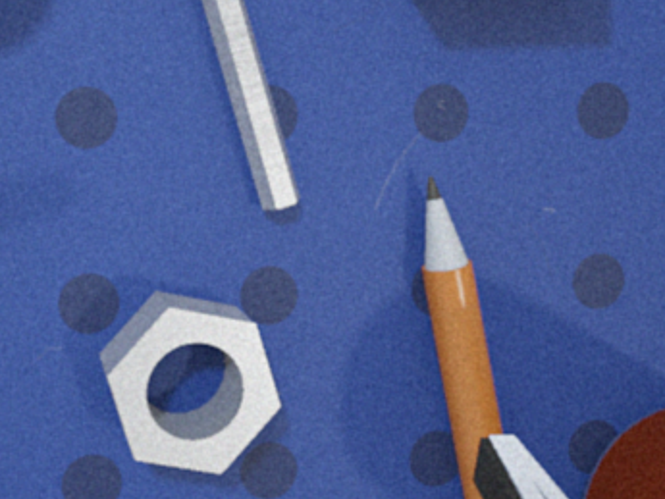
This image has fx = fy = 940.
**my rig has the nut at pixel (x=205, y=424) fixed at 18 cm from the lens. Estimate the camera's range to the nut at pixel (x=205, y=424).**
18 cm

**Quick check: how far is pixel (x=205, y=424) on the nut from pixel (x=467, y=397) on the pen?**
about 5.3 cm

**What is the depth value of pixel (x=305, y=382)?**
about 19.5 cm

